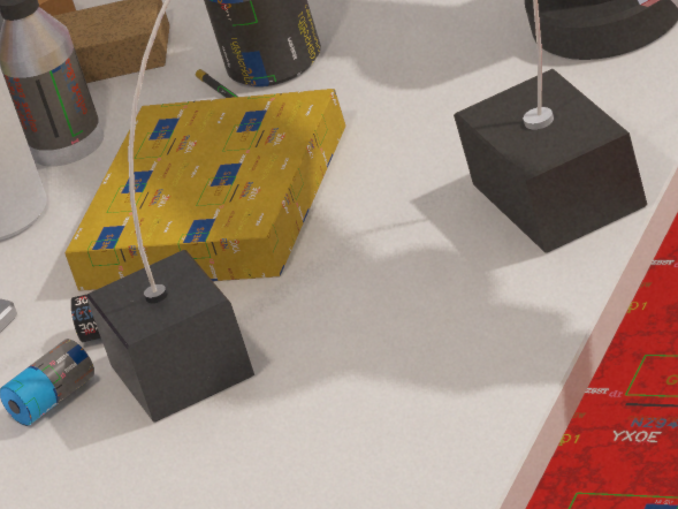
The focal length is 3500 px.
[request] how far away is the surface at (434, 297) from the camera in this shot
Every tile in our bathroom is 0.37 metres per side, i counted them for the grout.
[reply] The camera depth at the surface at (434, 297) is 2.42 metres.
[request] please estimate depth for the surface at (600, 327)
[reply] Relative to the camera, the surface at (600, 327) sits at a depth of 2.36 metres.
